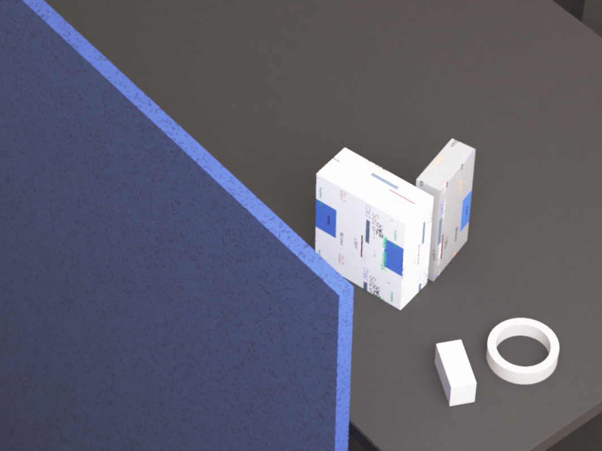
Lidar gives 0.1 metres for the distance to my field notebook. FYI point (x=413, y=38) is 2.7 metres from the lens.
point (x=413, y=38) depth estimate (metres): 2.7
